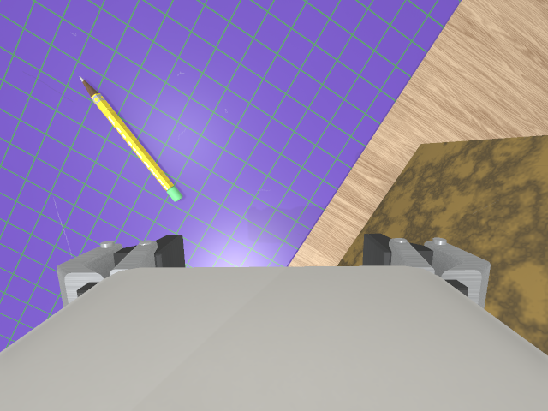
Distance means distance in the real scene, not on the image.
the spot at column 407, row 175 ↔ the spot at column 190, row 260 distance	75.7 centimetres
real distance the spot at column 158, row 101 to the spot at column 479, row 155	65.9 centimetres
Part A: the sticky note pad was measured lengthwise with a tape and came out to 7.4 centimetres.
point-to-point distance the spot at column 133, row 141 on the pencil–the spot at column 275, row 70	13.4 centimetres
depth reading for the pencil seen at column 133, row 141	21.8 centimetres
